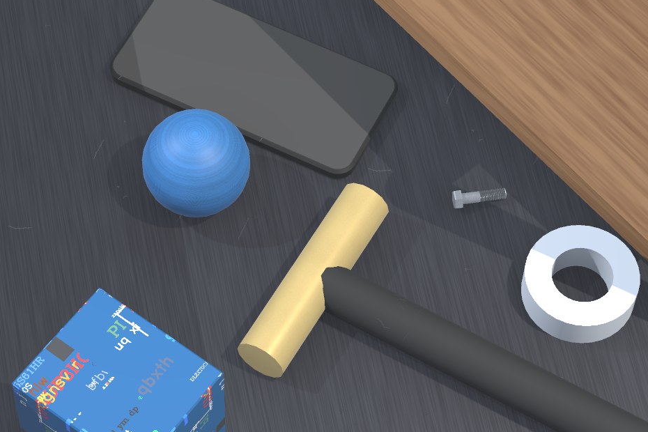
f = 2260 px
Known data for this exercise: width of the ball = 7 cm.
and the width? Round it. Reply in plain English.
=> For the ball, the width is 7 cm.
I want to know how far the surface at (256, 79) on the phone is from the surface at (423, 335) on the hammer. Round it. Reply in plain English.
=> Measured in 3D, the distance from the surface at (256, 79) on the phone to the surface at (423, 335) on the hammer is 24 cm.
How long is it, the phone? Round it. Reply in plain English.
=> Along its longest axis, the phone measures 19 cm.
